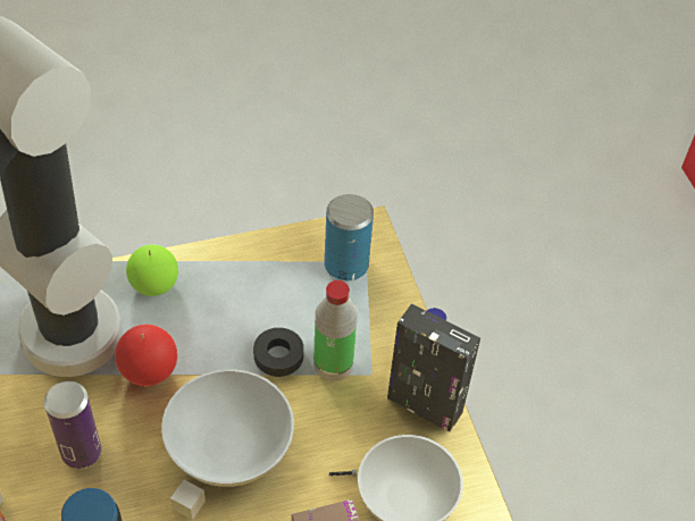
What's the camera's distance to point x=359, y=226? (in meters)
Approx. 1.55 meters
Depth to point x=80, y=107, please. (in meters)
Approx. 1.22 meters
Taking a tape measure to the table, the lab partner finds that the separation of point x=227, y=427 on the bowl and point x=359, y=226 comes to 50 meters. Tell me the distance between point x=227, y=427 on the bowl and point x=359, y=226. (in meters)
It looks closer to 0.33 meters, so I'd double-check that 50 meters.
